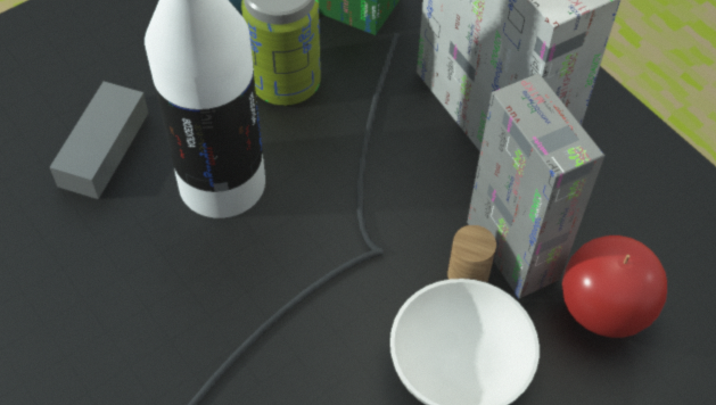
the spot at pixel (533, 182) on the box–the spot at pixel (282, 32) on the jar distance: 10.4 inches.
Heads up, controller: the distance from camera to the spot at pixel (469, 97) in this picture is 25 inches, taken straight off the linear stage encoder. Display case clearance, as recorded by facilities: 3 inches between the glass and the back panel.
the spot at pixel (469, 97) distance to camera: 25 inches.
